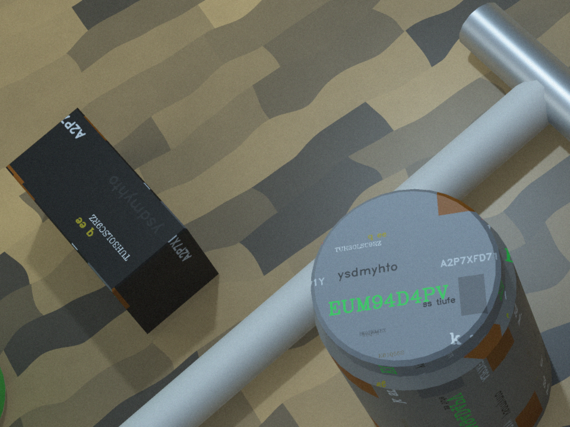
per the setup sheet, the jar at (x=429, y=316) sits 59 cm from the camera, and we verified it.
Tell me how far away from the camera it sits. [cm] The depth of the jar at (x=429, y=316) is 59 cm.
